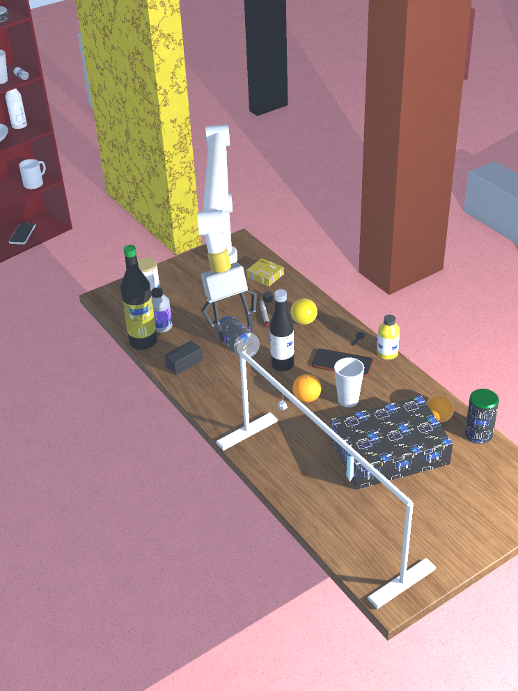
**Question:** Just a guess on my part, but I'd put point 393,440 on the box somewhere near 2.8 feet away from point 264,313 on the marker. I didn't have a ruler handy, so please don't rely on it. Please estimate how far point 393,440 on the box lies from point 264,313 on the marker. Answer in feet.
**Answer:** They're about 2.1 feet apart.

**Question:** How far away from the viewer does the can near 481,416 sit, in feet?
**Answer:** Roughly 7.3 feet.

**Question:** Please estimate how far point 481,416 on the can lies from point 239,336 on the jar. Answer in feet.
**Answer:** Roughly 2 feet.

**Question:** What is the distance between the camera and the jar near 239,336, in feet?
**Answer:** I'd estimate 7.6 feet.

